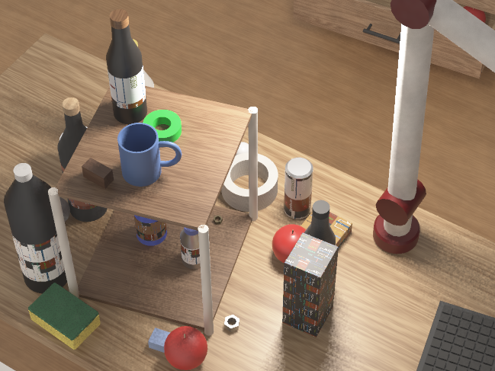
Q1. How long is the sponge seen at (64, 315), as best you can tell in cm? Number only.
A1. 12

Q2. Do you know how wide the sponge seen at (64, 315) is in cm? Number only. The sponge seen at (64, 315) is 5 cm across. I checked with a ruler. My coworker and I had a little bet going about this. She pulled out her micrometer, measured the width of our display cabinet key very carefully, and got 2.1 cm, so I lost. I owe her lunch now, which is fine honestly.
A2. 5

